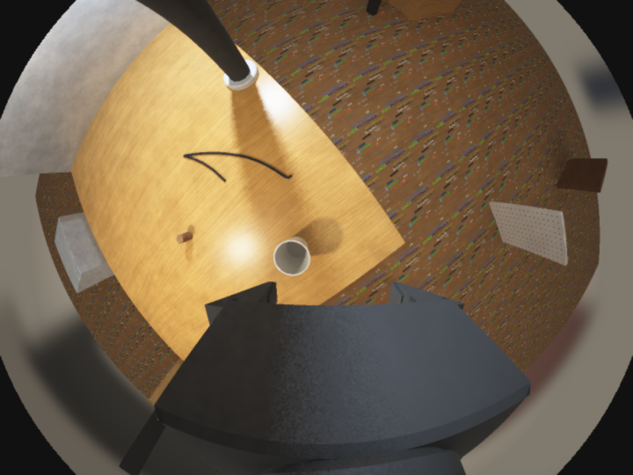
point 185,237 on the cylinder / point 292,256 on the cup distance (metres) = 0.28
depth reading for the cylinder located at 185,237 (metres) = 0.46
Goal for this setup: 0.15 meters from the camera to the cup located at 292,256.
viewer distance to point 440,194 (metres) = 1.36
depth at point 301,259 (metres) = 0.48
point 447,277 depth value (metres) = 1.5
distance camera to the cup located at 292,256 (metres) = 0.5
